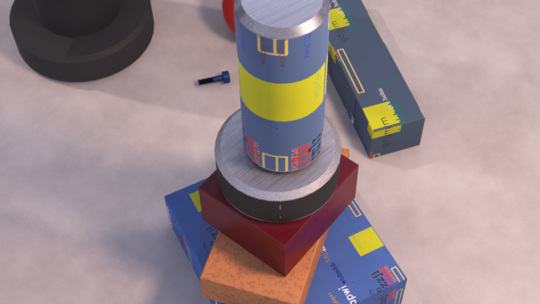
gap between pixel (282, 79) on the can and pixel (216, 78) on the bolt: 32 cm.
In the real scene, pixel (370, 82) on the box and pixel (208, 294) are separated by 24.2 cm, point to point.
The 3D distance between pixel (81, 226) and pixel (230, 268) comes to 16.8 cm.
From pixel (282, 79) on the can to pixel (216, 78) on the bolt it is 32 cm.
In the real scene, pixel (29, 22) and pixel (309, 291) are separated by 37.4 cm, point to point.
